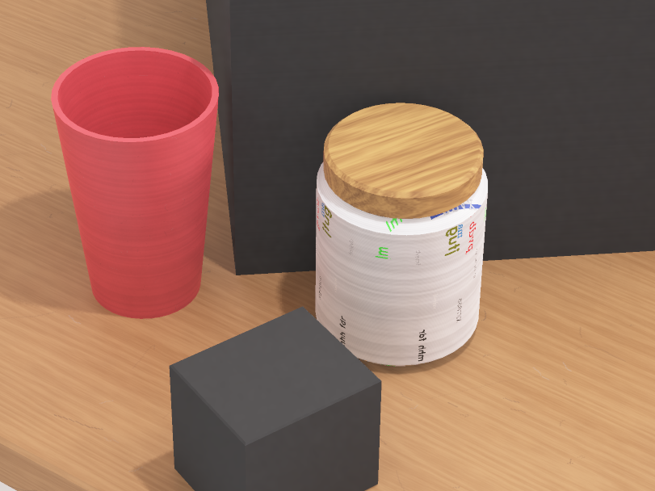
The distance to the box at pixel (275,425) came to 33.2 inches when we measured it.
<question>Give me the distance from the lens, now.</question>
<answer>33.2 inches.</answer>
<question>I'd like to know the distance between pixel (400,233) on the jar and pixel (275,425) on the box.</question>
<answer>4.5 inches.</answer>
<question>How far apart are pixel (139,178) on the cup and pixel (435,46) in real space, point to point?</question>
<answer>5.8 inches.</answer>
